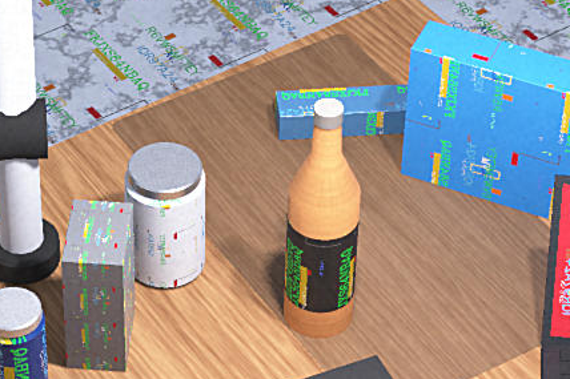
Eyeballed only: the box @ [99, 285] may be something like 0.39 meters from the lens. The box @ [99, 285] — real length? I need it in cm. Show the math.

Distance from the camera: about 247.9 cm
Edges: (96, 200), (100, 368)
Span in the image = sqrt((100 - 96)^2 + (368 - 200)^2) = 168 px
Focal length: about 2320 px
True span = distance from the camera * span in the image / focal length = 247.9 * 168 / 2320 = 18.0 cm
